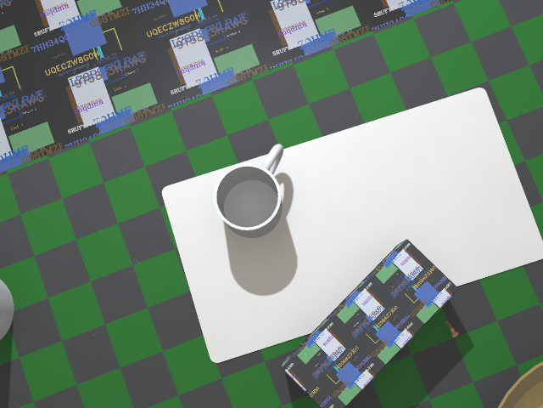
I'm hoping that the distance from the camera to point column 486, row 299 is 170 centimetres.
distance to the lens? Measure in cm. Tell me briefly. The scene depth at point column 486, row 299 is 77 cm.
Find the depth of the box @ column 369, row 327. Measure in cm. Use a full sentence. The distance from the camera to the box @ column 369, row 327 is 70 cm.
